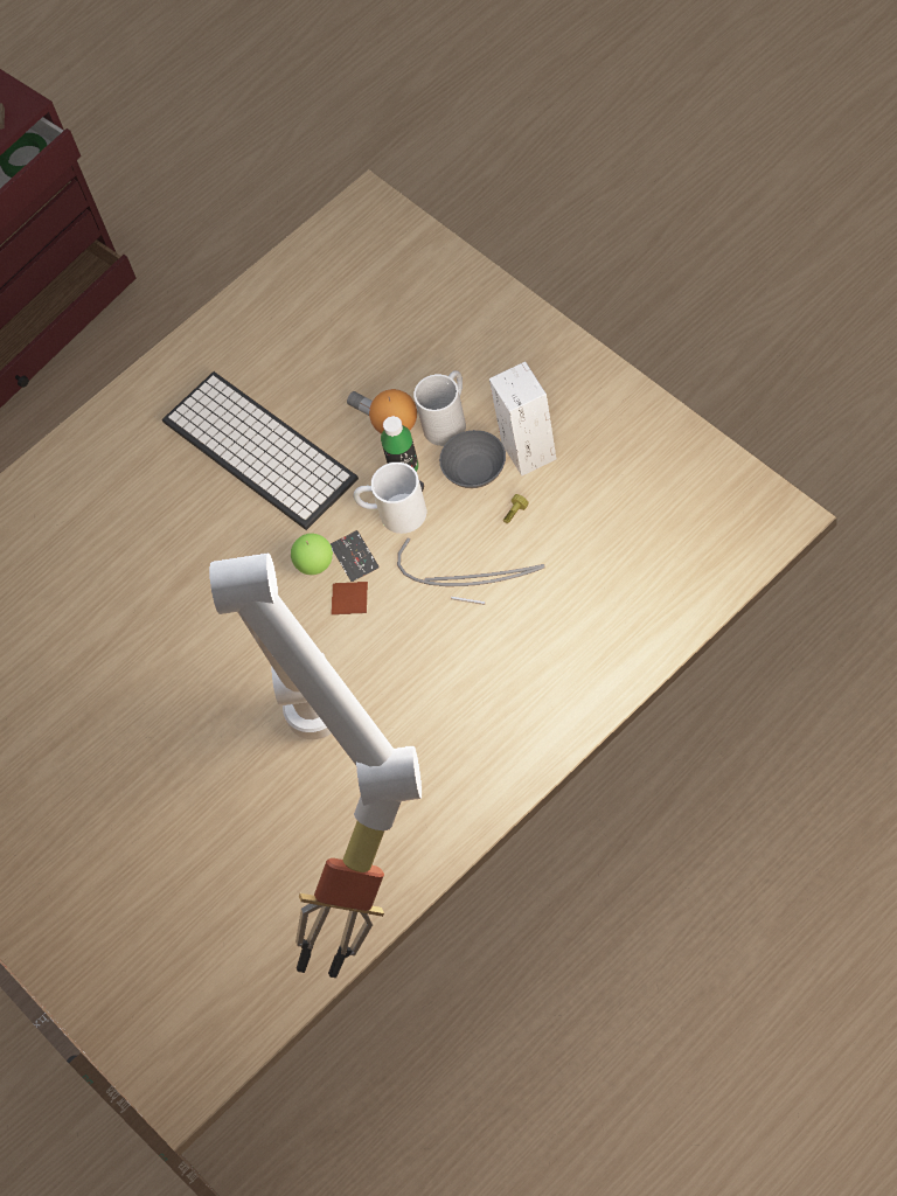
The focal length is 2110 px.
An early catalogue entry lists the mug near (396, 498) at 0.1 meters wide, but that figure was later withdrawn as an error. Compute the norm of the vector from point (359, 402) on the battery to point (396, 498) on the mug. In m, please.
roughly 0.2 m
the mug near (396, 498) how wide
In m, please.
The mug near (396, 498): about 0.11 m.
